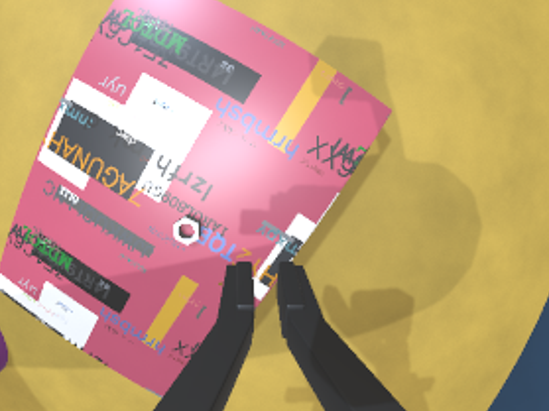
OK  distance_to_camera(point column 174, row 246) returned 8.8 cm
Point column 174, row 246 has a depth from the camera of 8.8 cm.
